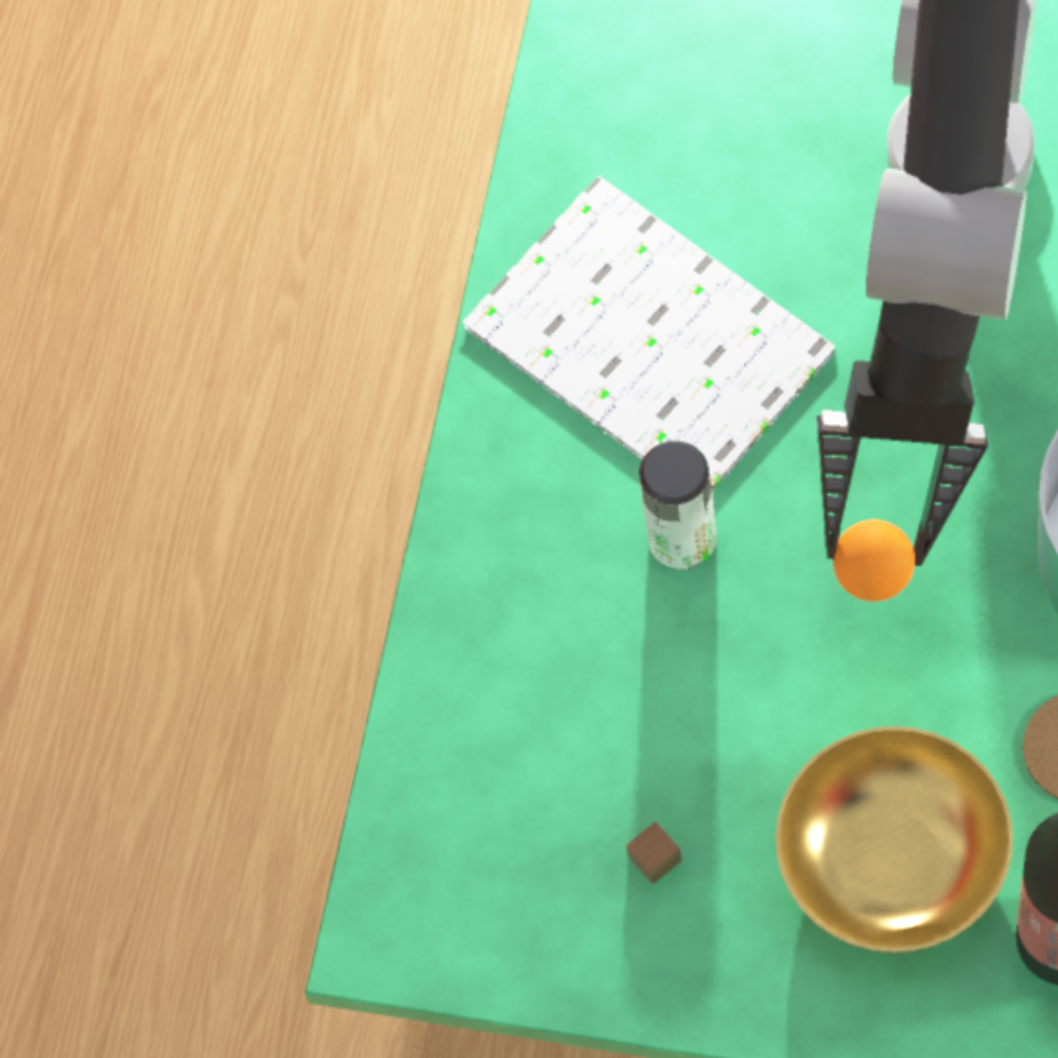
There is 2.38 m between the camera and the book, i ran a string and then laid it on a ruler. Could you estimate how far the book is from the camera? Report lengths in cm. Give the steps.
Depth ≈ 238.0 cm (your figure)
There's nothing to calculate: the depth is 238.0 cm.
